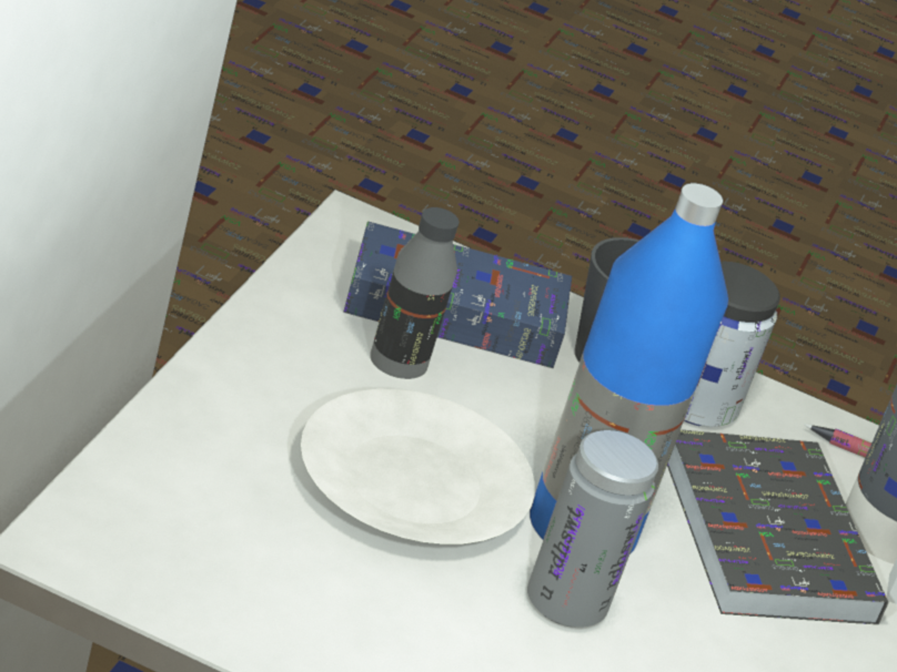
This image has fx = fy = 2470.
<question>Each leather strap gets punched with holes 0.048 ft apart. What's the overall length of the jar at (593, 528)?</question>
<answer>The longest visible dimension of the jar at (593, 528) is 0.5 ft.</answer>
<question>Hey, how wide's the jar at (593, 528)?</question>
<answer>Edge to edge, the jar at (593, 528) spans 0.2 ft.</answer>
